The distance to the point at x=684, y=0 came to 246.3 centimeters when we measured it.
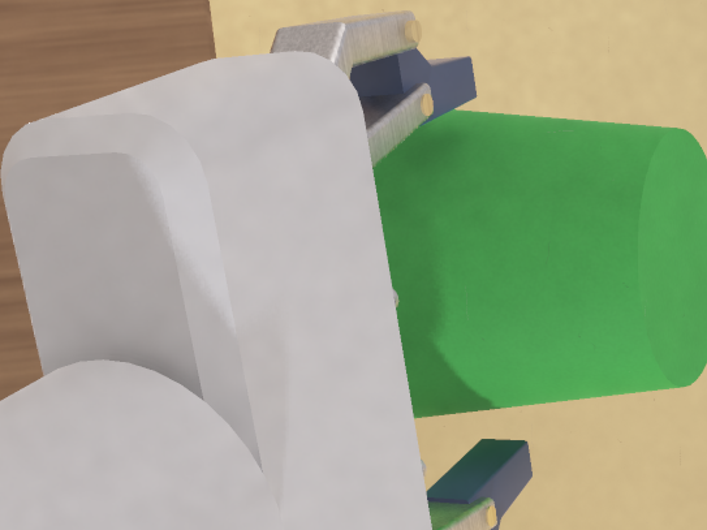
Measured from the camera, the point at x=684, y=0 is 246.3 centimeters away.
